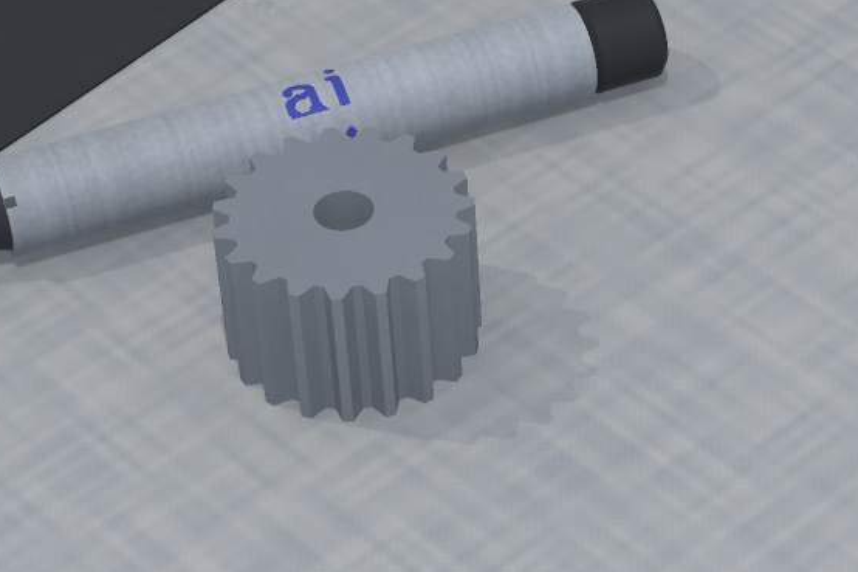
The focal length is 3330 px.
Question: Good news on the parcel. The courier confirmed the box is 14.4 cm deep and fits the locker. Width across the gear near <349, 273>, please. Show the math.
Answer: Depth ≈ 38.9 cm
Endpoints: (219, 282), (477, 265)
Size in the image = √((477 - 219)² + (282 - 265)²) = 259 px
Physical size = depth × size in the image / focal length = 38.9 × 259 / 3330 = 3.0 cm
